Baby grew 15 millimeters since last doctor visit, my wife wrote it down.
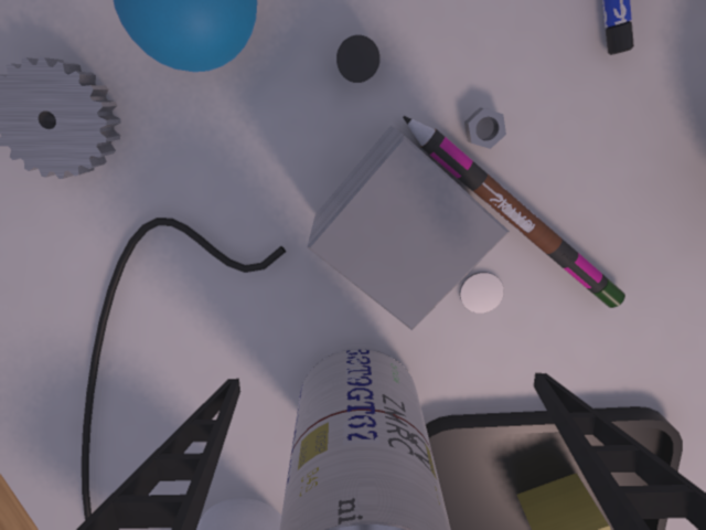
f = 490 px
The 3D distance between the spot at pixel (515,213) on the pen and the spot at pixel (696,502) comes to 142 millimeters.
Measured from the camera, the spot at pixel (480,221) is 187 millimeters away.
